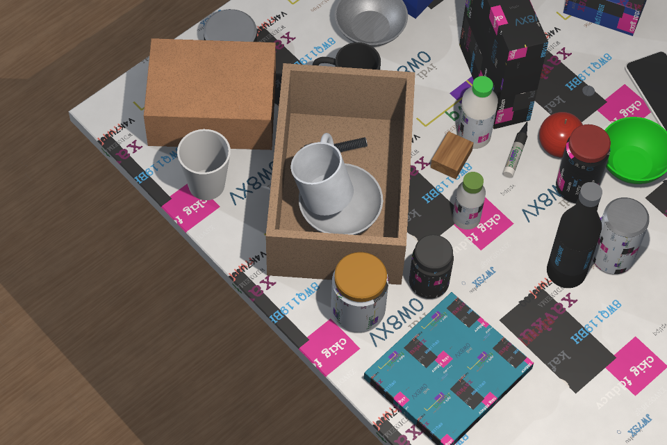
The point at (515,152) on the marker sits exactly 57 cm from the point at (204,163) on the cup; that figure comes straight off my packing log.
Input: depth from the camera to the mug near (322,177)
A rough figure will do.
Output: 291 cm
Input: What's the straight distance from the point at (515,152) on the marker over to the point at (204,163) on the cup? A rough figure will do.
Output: 57 cm
